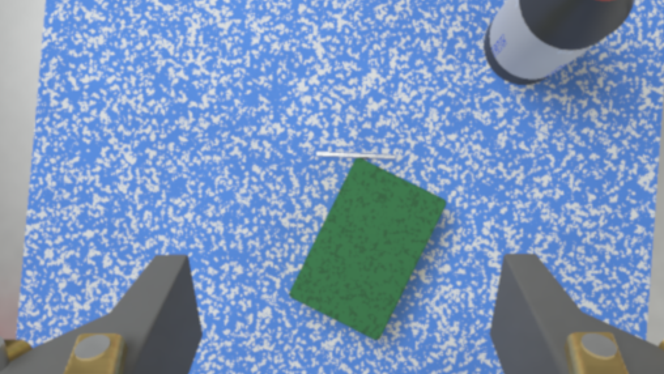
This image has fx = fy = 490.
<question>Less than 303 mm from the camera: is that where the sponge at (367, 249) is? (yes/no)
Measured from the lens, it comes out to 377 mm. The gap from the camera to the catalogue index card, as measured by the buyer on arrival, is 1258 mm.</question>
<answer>No</answer>
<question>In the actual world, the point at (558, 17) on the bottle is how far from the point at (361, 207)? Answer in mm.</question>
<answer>Roughly 184 mm</answer>
